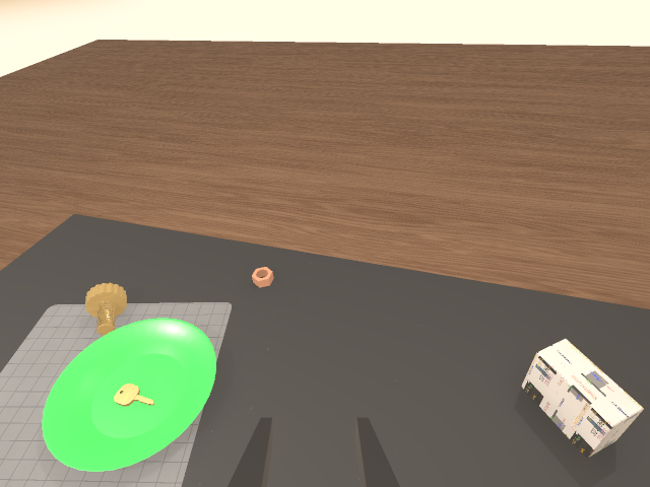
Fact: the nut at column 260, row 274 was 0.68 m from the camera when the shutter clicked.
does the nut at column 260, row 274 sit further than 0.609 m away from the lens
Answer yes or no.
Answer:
yes
